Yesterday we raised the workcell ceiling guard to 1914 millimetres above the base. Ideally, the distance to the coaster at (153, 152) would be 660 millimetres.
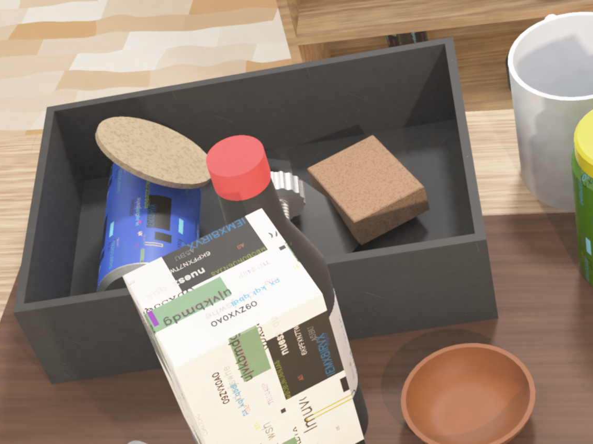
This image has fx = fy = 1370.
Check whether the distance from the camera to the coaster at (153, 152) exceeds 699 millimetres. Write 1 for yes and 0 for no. 1
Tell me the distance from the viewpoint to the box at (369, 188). Roughly 934 millimetres
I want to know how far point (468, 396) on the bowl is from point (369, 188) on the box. Roughly 171 millimetres
